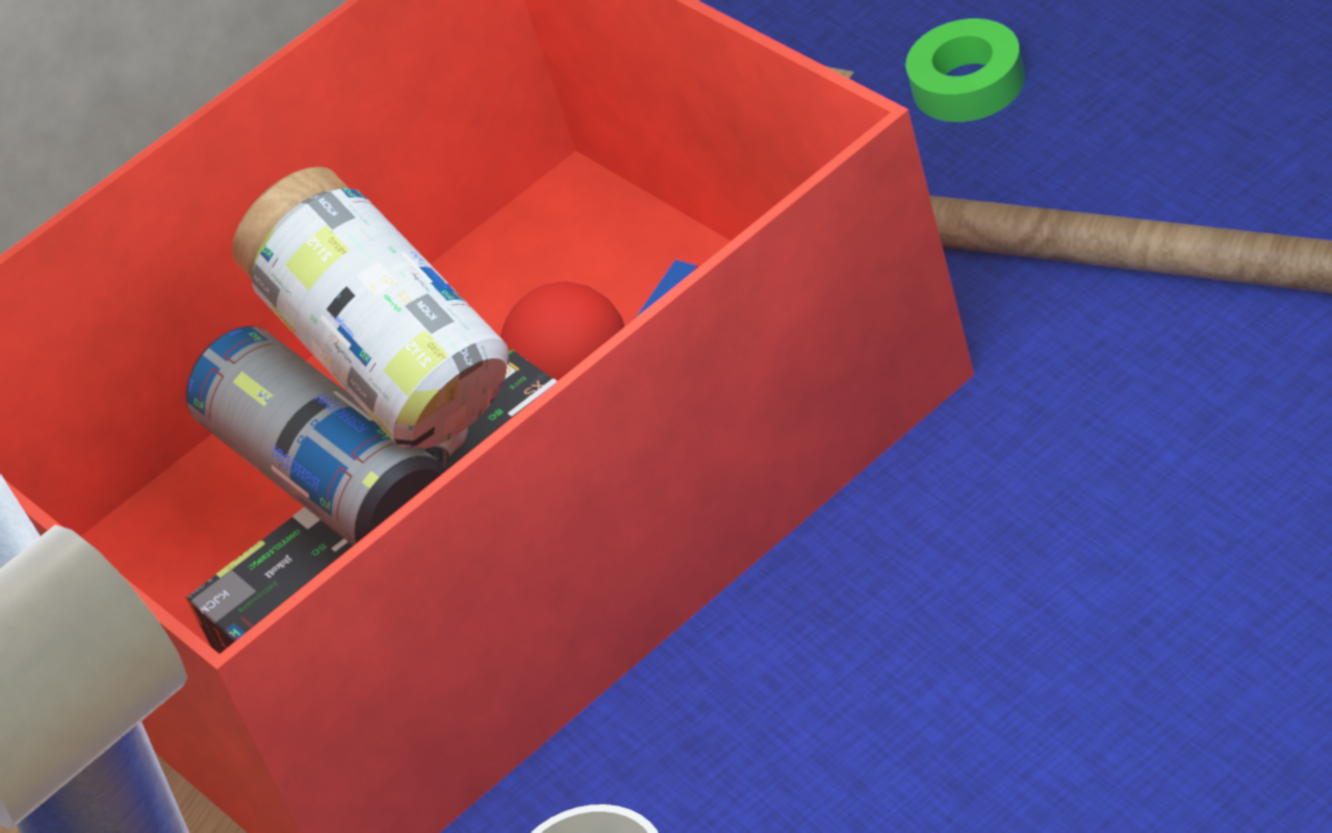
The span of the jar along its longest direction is 0.14 m.
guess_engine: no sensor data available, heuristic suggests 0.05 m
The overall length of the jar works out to 0.14 m.
